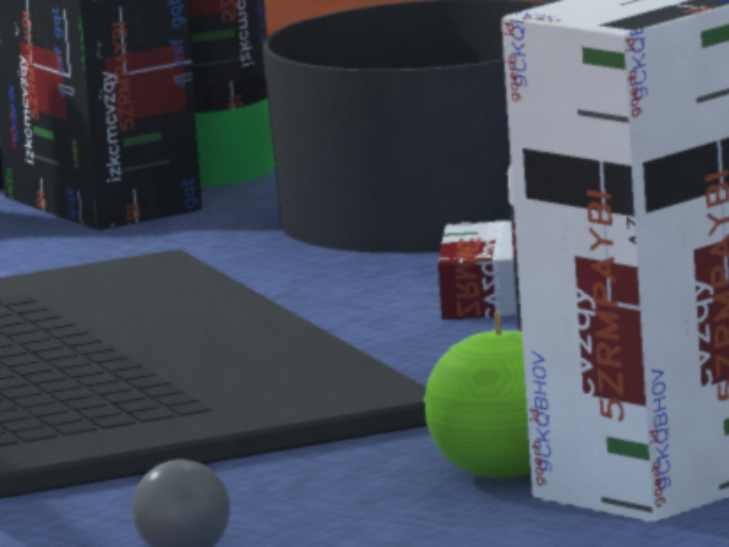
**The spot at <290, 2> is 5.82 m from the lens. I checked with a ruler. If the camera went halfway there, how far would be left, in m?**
2.91 m

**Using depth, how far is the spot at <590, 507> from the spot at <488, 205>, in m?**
0.39 m

